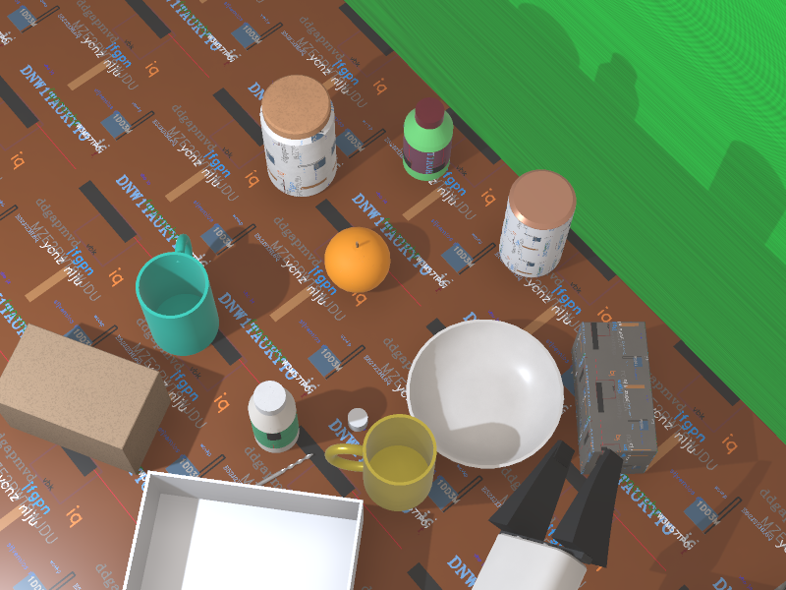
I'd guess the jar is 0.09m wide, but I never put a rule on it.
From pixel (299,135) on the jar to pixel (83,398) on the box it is 0.33m.
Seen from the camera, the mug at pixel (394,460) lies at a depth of 1.37m.
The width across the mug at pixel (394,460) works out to 0.08m.
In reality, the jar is 0.07m wide.
